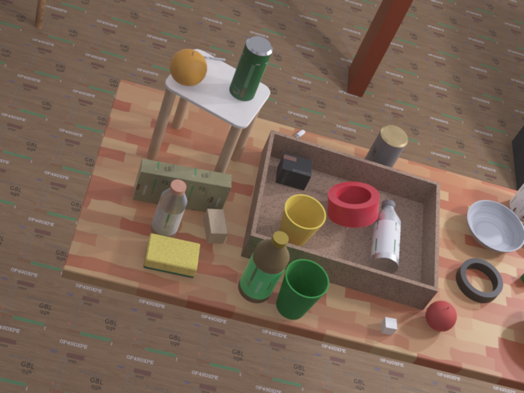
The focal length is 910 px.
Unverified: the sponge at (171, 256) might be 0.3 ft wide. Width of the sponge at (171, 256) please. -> It's about 0.2 ft across.
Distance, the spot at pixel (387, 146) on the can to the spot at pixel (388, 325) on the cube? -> approx 1.4 ft
